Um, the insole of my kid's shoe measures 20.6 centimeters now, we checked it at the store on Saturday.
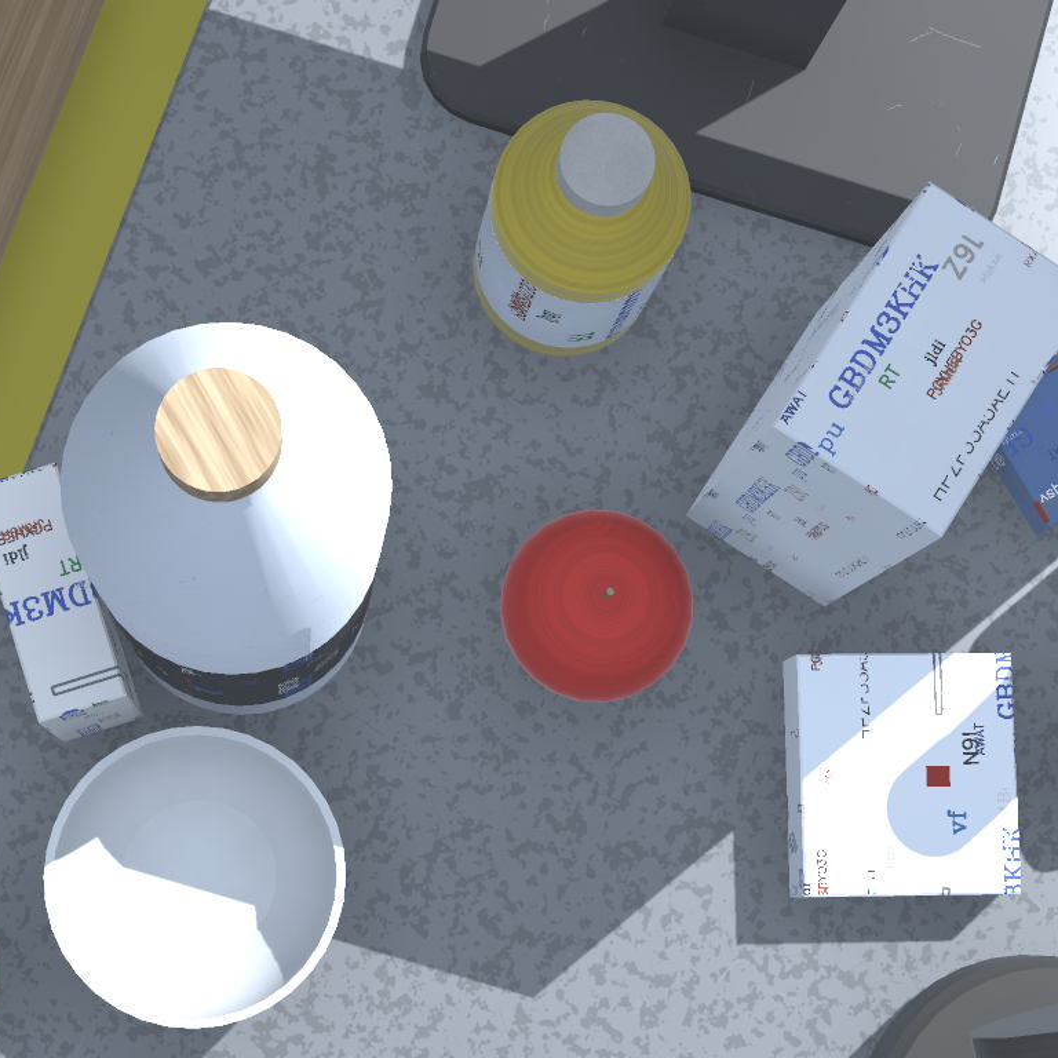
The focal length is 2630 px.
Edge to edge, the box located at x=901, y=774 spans 7.9 centimeters.
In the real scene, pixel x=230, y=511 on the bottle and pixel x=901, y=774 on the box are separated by 34.6 centimeters, point to point.
